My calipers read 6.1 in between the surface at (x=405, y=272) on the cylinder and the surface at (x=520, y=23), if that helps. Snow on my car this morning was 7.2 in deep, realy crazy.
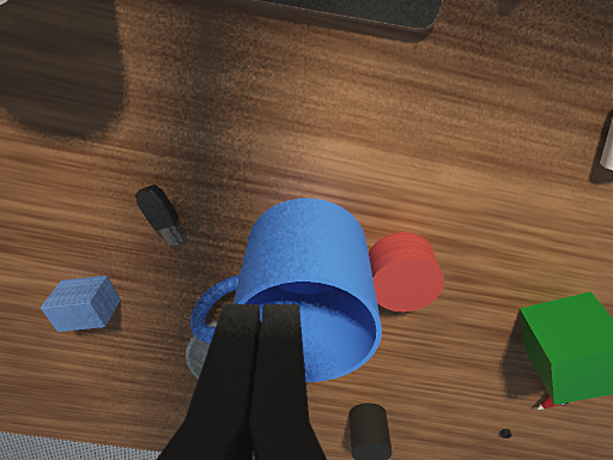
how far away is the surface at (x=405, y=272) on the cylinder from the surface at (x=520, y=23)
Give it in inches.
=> 6.1 in
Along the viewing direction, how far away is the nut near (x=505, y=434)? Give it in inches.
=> 16.6 in
